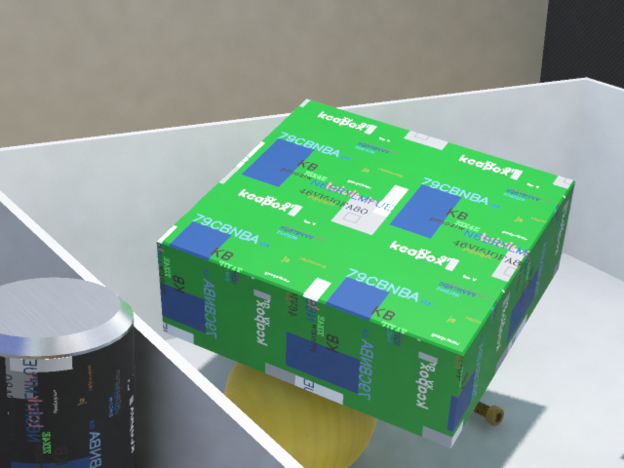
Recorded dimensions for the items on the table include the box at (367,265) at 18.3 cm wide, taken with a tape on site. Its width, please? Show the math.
True span = 18.3 cm (your figure)
There's nothing to calculate: the width is 18.3 cm.
